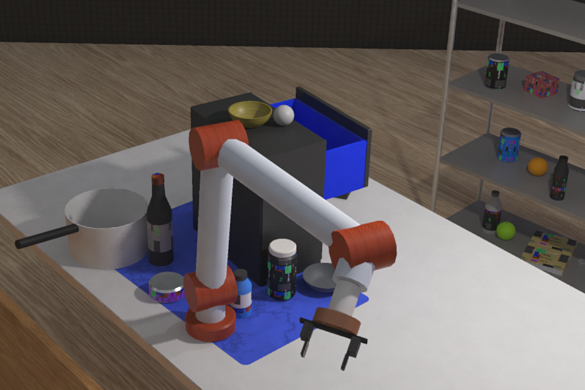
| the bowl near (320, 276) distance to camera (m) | 2.4 |
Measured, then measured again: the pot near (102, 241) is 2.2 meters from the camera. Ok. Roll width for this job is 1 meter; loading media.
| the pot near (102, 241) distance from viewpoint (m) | 2.2 |
